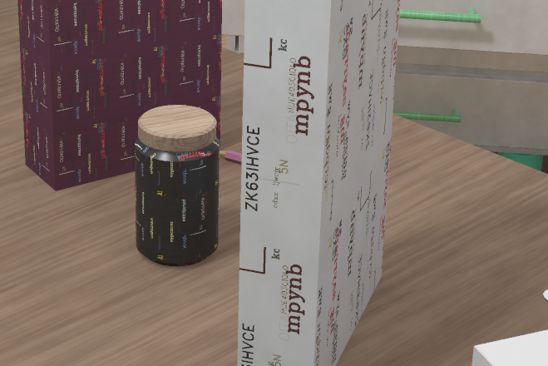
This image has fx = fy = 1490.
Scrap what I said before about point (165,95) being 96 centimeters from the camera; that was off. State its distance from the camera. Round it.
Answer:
129 centimeters.
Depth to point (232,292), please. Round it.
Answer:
113 centimeters.
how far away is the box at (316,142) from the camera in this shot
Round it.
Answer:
90 centimeters.
